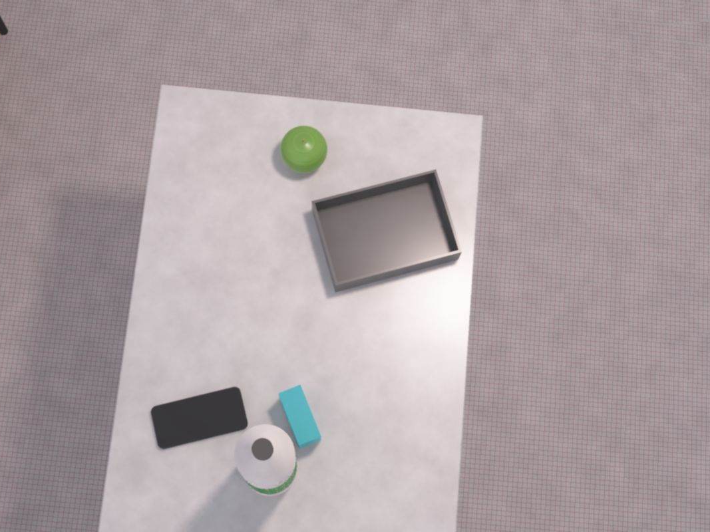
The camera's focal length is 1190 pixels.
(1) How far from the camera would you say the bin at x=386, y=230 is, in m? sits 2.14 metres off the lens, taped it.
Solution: 2.14 metres
